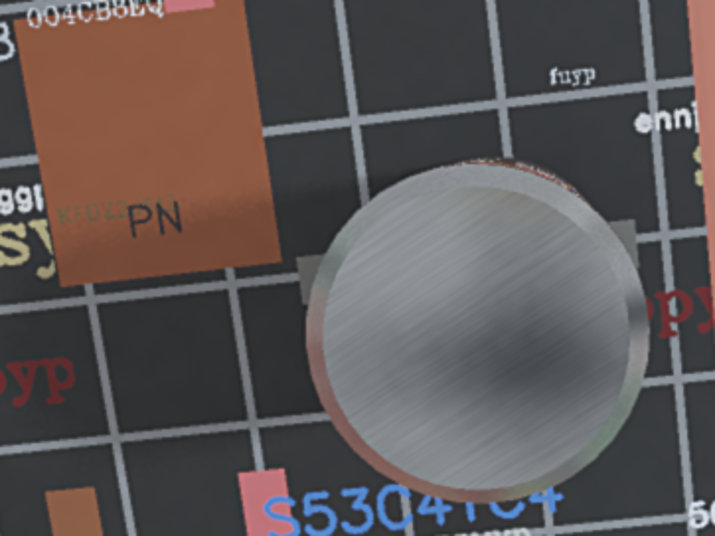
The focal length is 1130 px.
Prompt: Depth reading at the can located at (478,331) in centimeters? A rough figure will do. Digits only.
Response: 21

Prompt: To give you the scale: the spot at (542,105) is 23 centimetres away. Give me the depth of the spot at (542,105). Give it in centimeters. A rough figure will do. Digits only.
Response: 23

